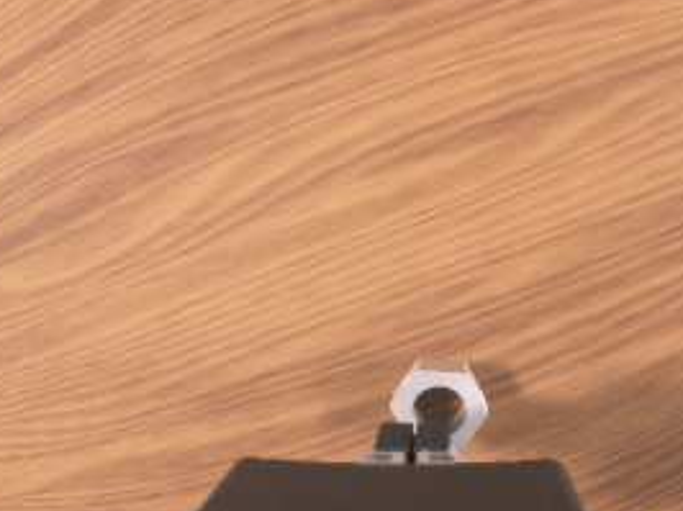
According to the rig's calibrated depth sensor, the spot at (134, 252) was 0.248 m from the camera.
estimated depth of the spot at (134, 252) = 0.248 m
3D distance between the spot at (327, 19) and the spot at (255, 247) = 0.1 m
